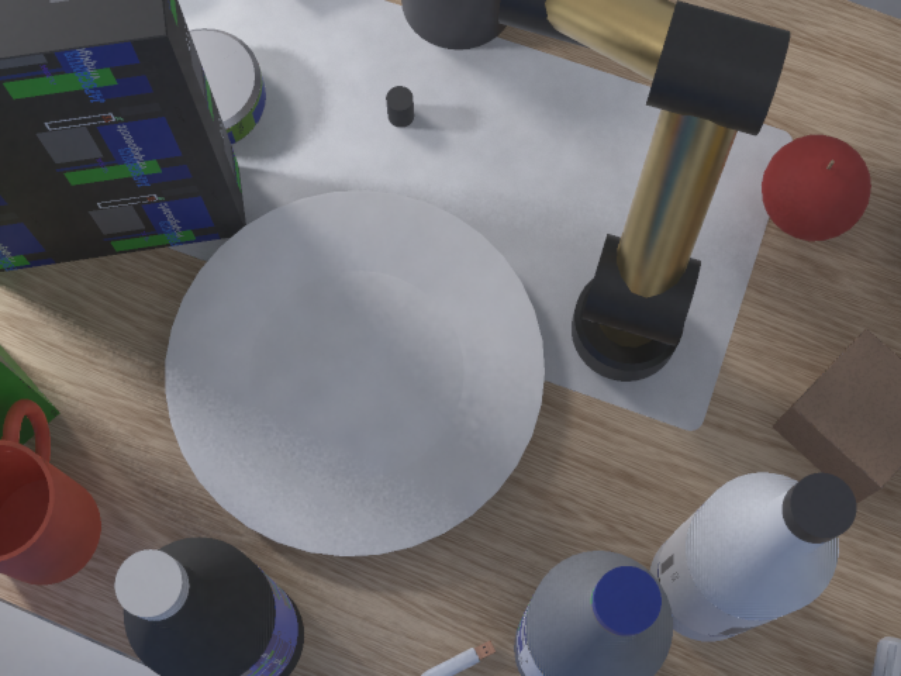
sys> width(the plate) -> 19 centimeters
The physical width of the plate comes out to 19 centimeters.
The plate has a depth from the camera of 69.5 centimeters.
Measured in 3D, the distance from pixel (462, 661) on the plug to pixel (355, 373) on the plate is 15.4 centimeters.
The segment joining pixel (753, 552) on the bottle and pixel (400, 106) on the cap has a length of 32.6 centimeters.
